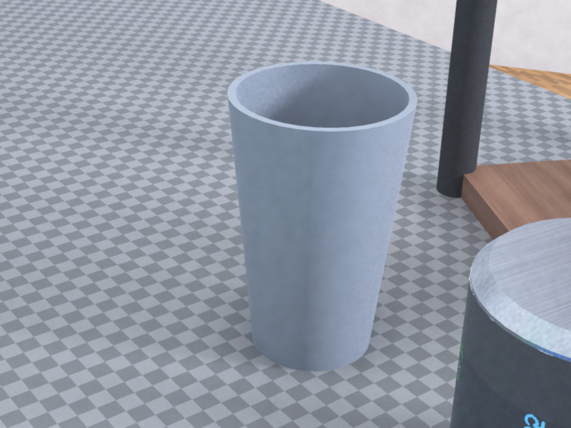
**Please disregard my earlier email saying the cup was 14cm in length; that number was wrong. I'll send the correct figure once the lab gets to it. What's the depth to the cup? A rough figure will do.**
It's 36cm away.

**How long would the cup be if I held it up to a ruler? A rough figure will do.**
It's about 12cm long.

